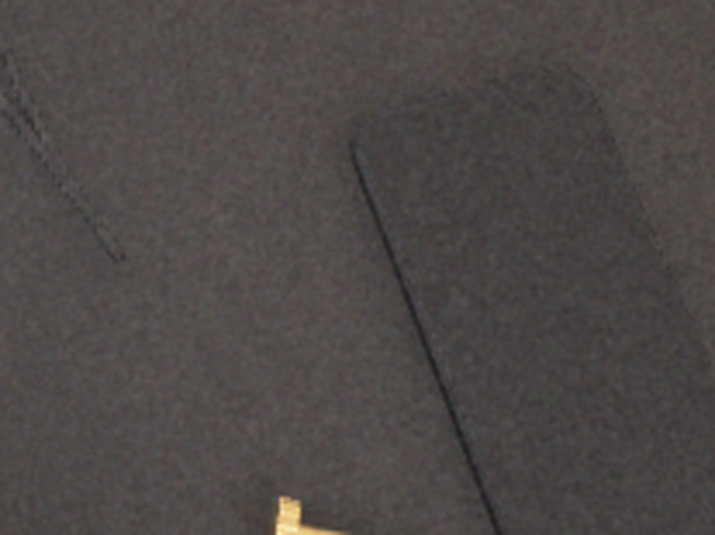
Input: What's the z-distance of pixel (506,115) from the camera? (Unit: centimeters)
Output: about 36.5 centimetres
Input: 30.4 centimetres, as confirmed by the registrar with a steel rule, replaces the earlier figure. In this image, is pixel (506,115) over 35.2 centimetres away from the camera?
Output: nope
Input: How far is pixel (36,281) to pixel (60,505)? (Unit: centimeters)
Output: about 5.2 centimetres
